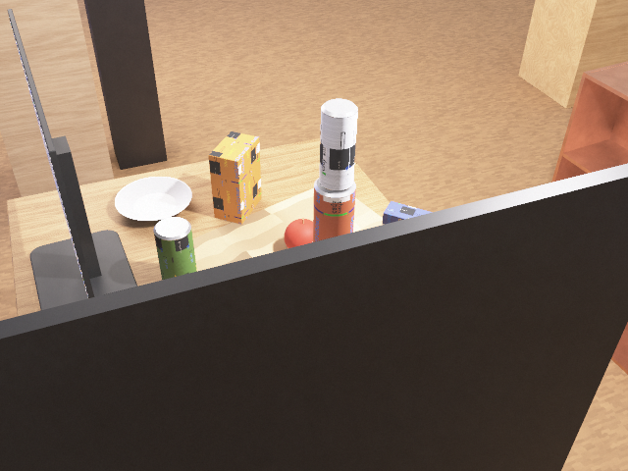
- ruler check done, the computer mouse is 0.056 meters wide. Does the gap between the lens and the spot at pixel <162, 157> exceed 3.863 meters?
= no
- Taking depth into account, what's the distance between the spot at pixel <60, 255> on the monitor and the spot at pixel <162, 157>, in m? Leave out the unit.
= 1.615
